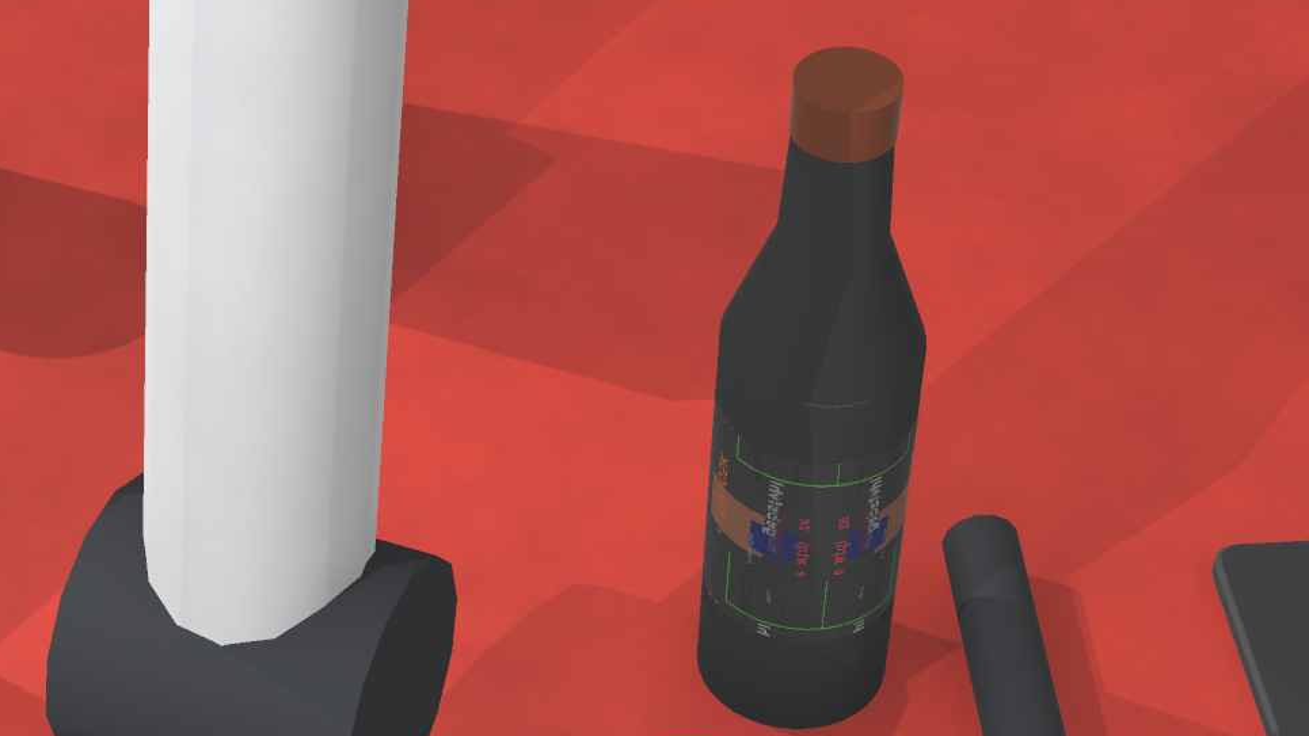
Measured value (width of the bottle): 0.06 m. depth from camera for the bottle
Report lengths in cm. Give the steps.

Actual size ≈ 6.0 cm (as stated)
Opposite edges: (717, 375), (919, 399)
Size in pixels = √((919 − 717)² + (399 − 375)²) = 203 px
Focal length ≈ 3270 px
Distance = focal length × actual size ÷ size in pixels = 3270 × 6.0 ÷ 203 = 96.7 cm
